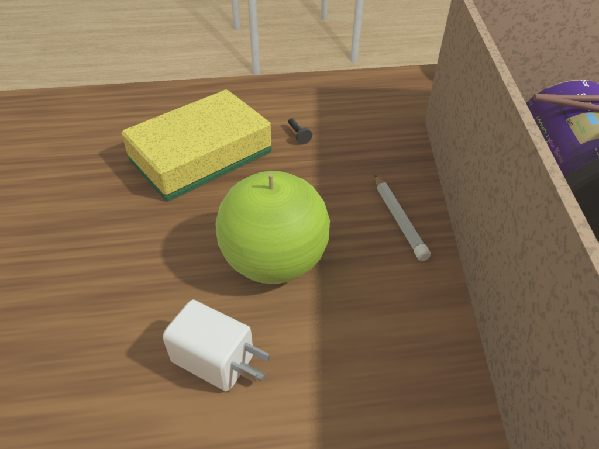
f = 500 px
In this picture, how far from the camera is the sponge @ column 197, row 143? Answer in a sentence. The distance from the camera to the sponge @ column 197, row 143 is 0.38m.
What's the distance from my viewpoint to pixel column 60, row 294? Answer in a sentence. Pixel column 60, row 294 is at a depth of 0.319m.
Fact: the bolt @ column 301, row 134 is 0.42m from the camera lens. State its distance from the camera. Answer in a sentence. Seen from the camera, the bolt @ column 301, row 134 lies at a depth of 0.42m.
